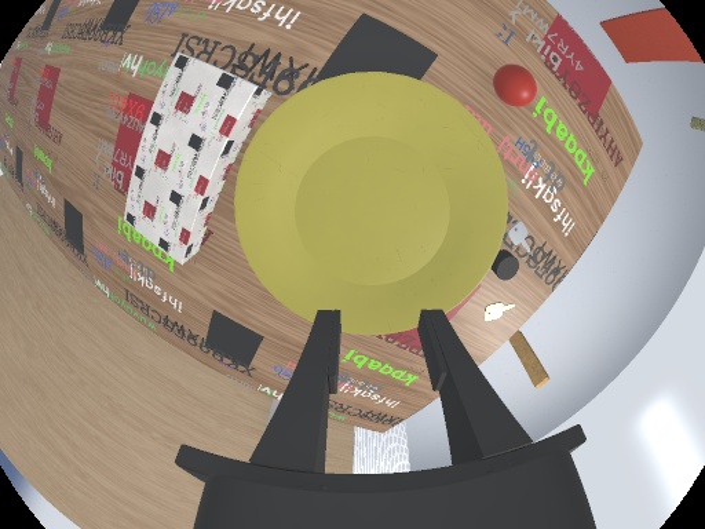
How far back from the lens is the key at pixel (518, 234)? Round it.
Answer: 0.24 m
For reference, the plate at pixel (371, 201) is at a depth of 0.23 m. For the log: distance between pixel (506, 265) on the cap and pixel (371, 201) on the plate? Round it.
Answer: 0.16 m
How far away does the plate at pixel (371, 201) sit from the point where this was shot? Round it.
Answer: 0.23 m
